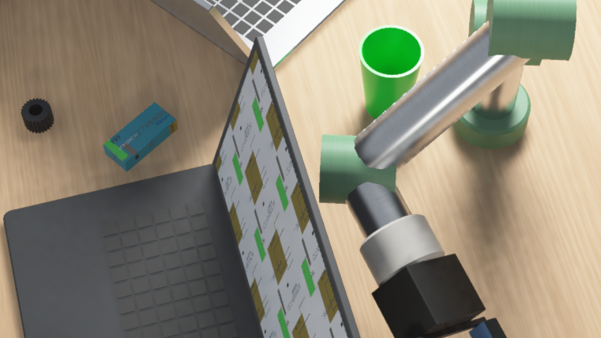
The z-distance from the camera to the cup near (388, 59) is 147.9cm.
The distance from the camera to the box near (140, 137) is 146.3cm.
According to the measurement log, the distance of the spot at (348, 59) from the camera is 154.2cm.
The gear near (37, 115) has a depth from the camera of 147.6cm.
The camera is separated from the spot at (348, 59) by 154.2cm.
